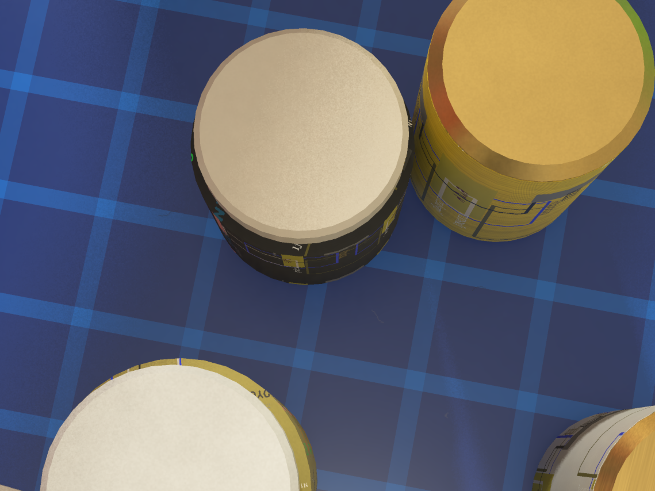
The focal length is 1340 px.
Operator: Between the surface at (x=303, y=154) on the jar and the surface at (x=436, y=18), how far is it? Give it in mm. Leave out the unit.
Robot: 135
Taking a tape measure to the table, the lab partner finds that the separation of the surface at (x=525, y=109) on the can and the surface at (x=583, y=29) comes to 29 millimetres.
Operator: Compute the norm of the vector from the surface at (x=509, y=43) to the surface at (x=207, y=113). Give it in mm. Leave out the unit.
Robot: 92
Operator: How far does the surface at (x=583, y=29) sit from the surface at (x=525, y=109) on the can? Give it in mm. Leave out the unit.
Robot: 29
